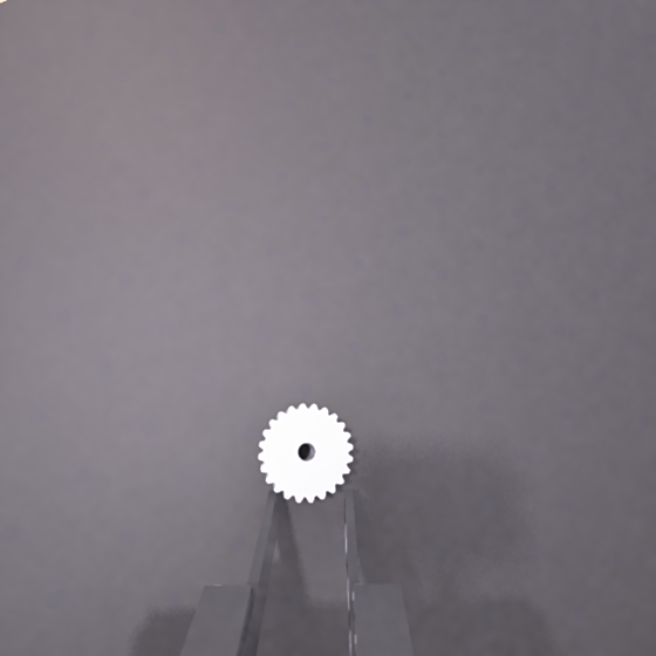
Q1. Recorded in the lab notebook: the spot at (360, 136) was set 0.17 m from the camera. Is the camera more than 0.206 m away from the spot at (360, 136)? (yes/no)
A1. no

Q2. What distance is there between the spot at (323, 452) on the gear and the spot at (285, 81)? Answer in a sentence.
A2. I get 0.144 m.

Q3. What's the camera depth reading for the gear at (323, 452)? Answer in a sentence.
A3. That's 0.123 m.

